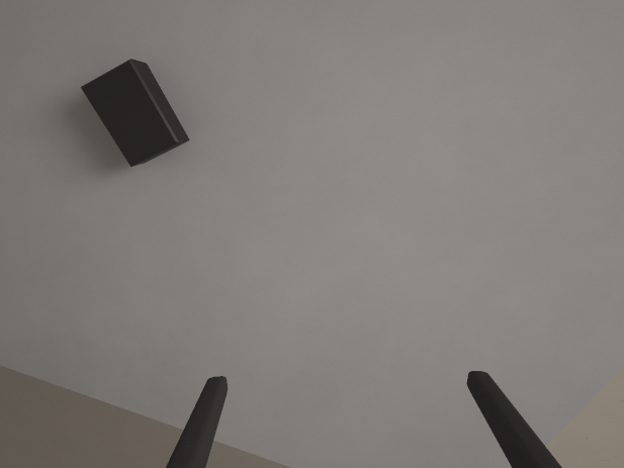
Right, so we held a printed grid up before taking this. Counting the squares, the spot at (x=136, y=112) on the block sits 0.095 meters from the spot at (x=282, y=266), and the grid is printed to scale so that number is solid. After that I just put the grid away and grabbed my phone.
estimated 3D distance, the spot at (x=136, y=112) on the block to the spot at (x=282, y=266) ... 0.095 meters
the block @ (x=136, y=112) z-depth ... 0.139 meters
